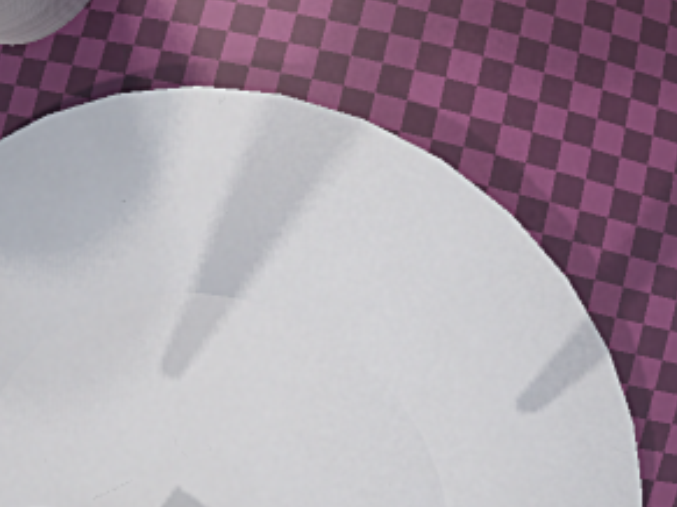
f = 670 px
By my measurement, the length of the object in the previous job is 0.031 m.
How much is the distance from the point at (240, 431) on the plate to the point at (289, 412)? ~0.014 m
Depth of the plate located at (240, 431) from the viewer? ~0.173 m
